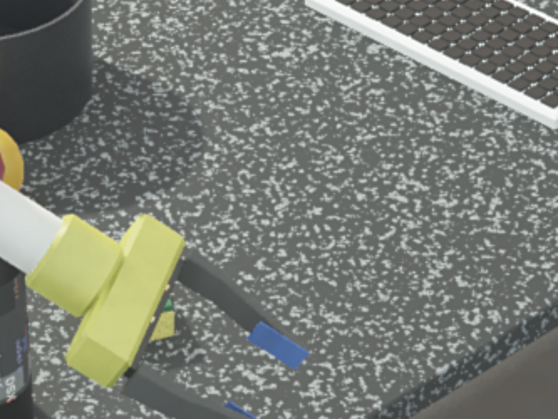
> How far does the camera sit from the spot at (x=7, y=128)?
Depth: 2.29 m.
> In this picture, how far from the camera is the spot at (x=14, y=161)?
Roughly 2.19 m.
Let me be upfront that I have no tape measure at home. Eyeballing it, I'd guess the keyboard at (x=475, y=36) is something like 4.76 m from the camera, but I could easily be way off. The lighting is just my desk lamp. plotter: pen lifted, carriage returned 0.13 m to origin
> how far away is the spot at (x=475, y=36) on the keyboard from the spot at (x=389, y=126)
It's about 0.15 m.
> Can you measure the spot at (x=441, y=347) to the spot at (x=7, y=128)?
Approximately 0.46 m.
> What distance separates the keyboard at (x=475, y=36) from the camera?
About 2.42 m from the camera.
